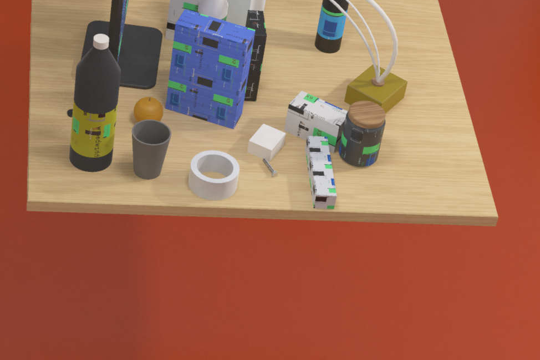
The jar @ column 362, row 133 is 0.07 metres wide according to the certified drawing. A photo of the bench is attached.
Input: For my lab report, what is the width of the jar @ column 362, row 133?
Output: 0.07 metres
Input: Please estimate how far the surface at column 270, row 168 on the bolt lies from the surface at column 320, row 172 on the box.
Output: 0.09 metres
